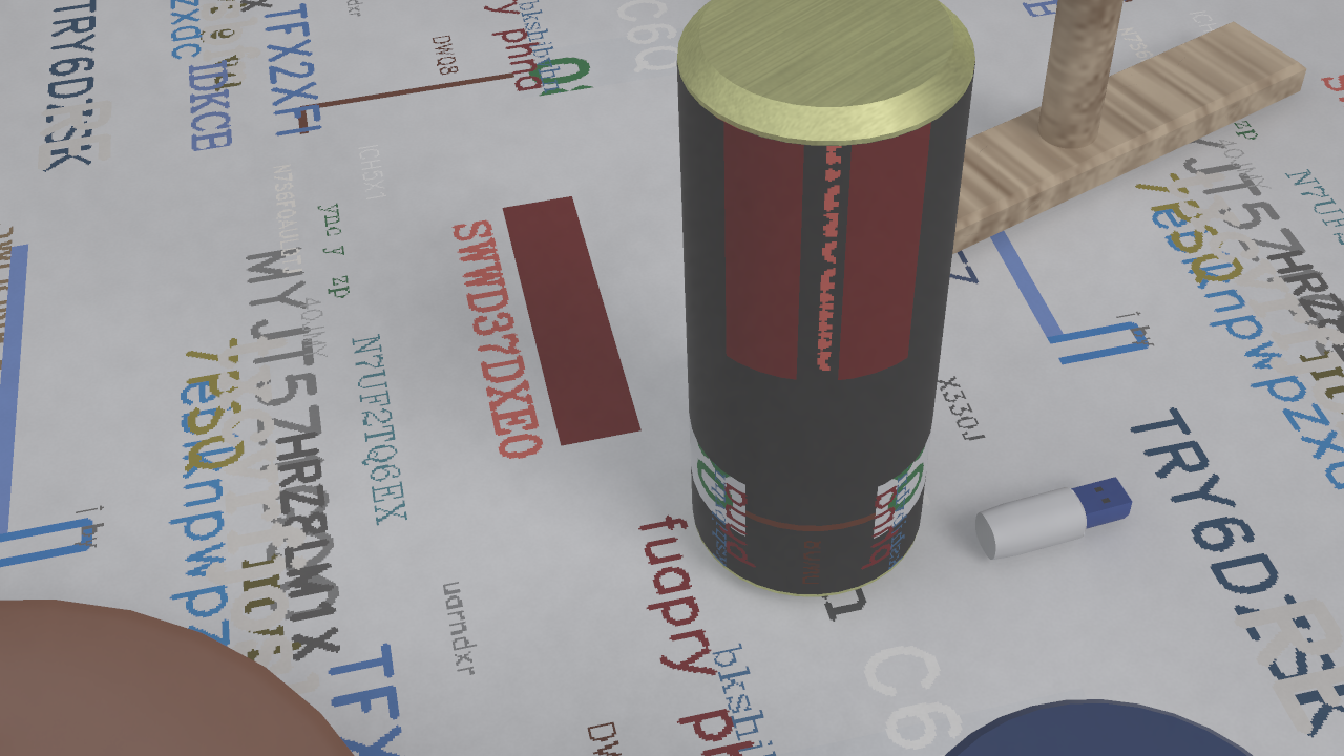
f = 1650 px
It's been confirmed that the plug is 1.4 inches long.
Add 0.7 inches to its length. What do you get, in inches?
Going by the figure you gave, it's 2.1 inches.

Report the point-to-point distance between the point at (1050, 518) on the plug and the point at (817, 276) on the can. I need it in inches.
4.1 inches

